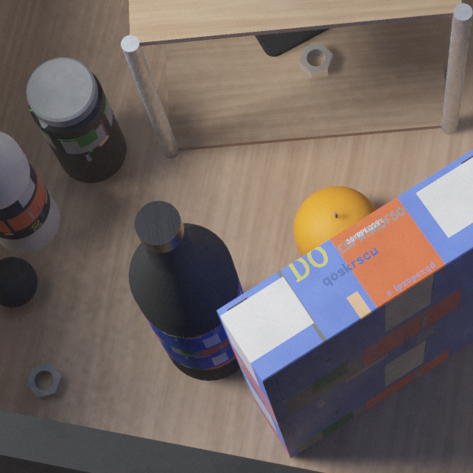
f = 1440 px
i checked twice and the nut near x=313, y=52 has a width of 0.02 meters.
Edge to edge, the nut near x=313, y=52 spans 0.02 meters.
